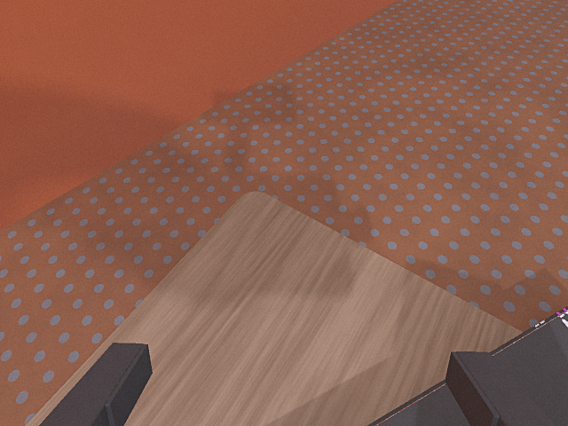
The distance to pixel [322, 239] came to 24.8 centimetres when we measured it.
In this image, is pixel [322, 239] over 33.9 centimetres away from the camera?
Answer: no
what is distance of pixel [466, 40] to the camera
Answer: approximately 40.9 centimetres
